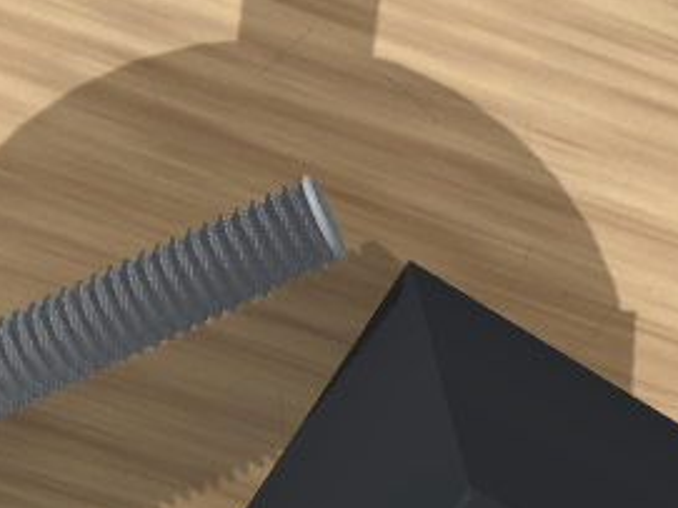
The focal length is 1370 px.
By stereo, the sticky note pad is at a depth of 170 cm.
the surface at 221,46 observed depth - 23.4 cm
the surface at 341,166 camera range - 24 cm
